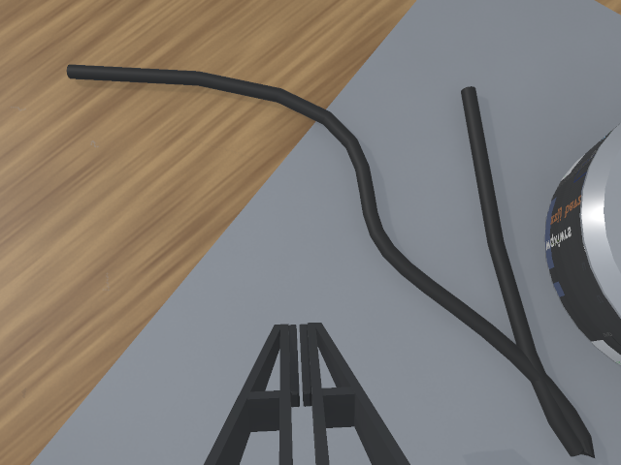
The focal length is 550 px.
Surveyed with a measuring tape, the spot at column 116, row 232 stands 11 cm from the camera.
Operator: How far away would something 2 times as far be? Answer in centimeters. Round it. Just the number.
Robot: 22
